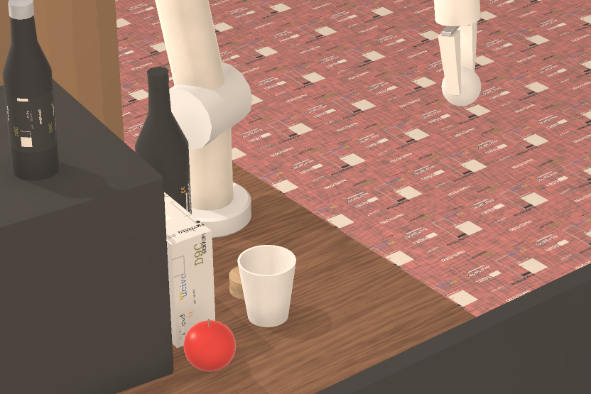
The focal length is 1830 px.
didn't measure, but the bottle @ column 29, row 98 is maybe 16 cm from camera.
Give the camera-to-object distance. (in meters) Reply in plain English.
It's roughly 2.23 metres from the lens.
